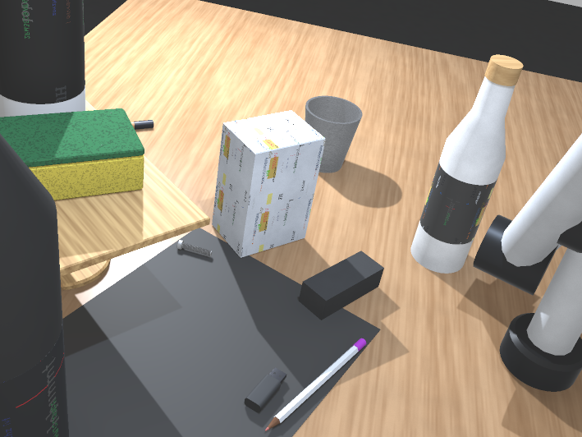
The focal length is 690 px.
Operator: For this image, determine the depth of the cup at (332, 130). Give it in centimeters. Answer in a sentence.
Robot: The z-distance from the camera to the cup at (332, 130) is 81.7 cm.
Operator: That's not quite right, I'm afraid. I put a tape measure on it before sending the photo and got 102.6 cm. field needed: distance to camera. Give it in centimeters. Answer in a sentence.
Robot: The distance from the camera to the cup at (332, 130) is 102.6 cm.
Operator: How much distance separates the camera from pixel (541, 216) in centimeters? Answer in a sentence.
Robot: Pixel (541, 216) sits 68.5 cm from the camera.
